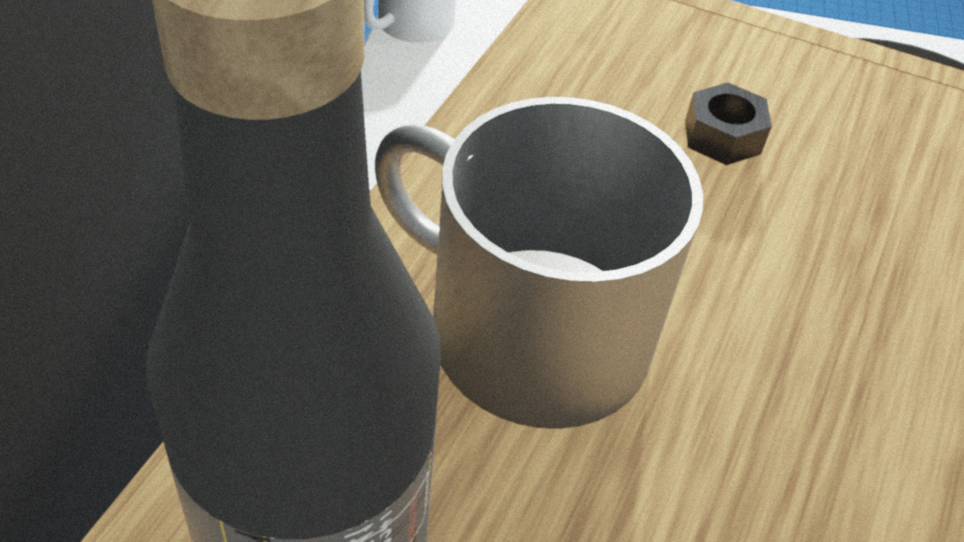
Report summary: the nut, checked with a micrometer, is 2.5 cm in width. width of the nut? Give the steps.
Real span ~ 2.5 cm (your figure)
So the width is 2.5 cm.
